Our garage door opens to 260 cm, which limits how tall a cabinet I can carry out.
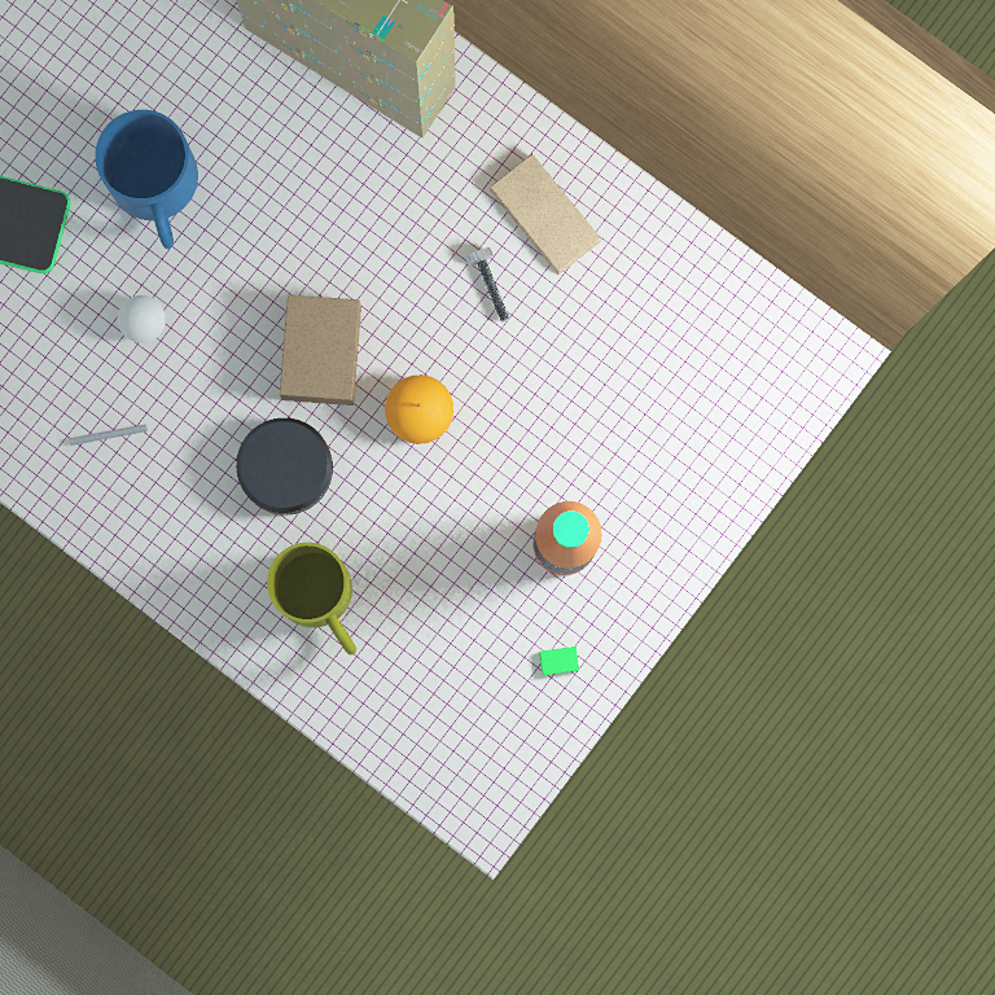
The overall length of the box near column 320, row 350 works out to 9 cm.
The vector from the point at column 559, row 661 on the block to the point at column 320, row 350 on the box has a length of 35 cm.
